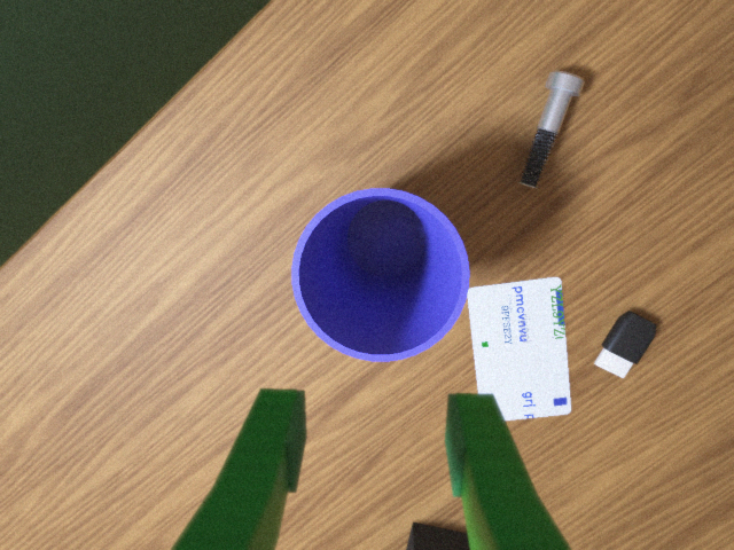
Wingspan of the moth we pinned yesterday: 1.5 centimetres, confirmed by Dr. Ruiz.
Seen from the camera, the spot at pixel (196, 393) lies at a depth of 36.2 centimetres.
